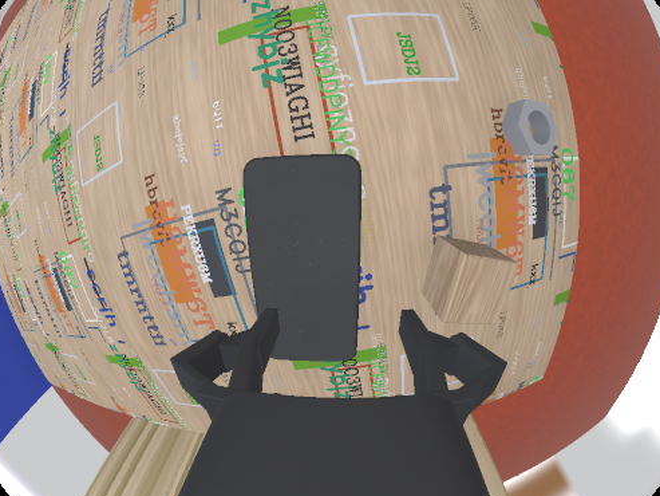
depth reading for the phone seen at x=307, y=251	16 cm
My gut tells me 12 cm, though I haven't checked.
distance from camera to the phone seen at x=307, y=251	16 cm
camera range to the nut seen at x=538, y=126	13 cm
